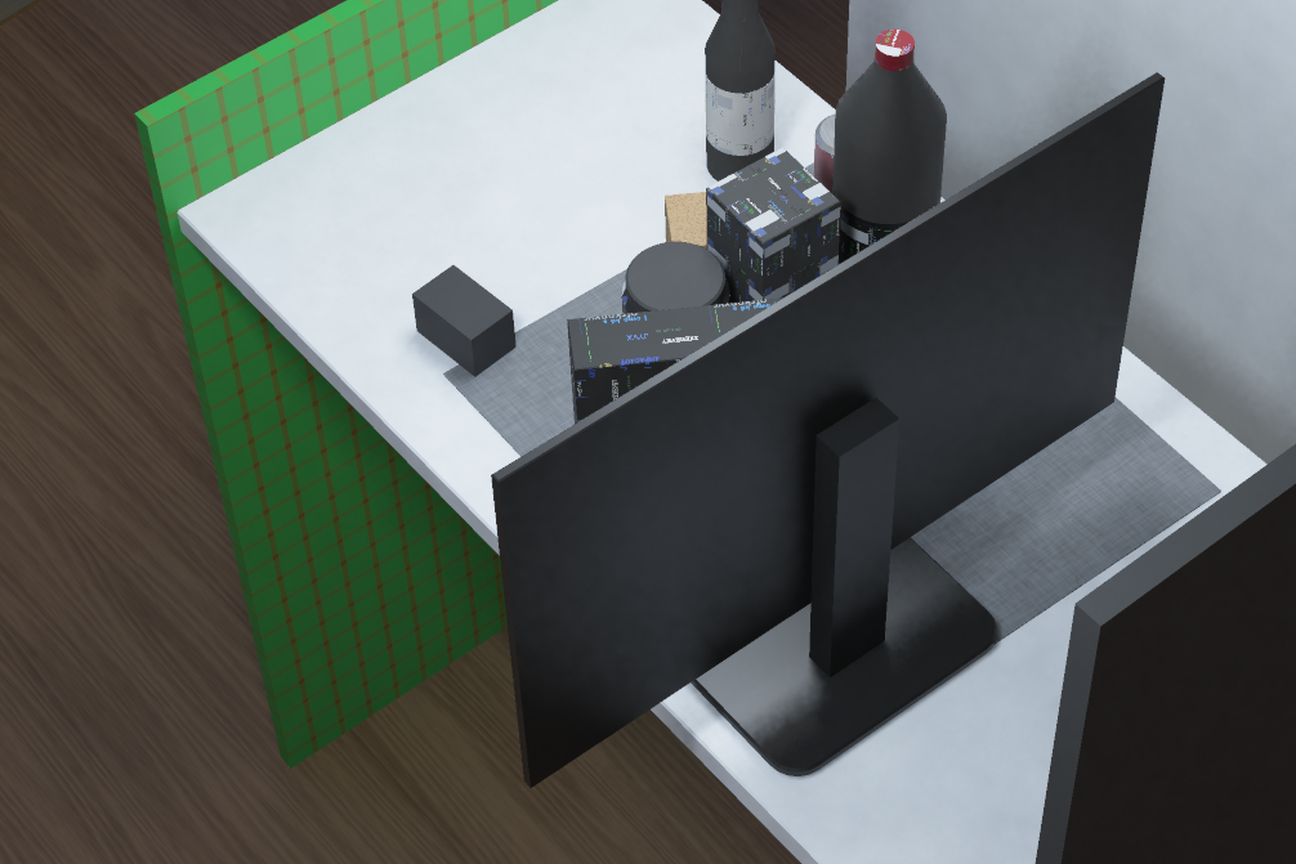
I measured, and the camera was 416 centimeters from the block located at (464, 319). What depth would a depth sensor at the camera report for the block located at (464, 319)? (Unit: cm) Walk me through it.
Distance from the camera ≈ 416.0 cm (from the question)
No estimate is needed, so the answer is 416.0 cm.
